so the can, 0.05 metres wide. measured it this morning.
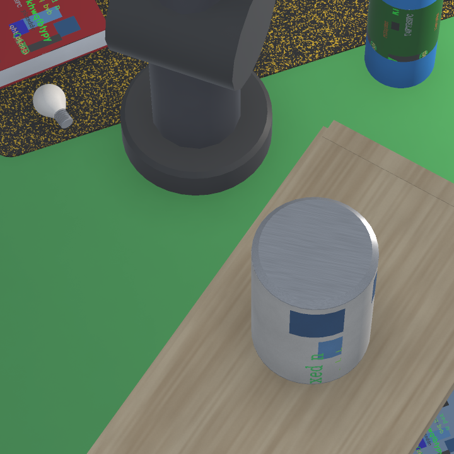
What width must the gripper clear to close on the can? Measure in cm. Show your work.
Real size ≈ 5.0 cm (from the question)
There's nothing to calculate: the width is 5.0 cm.
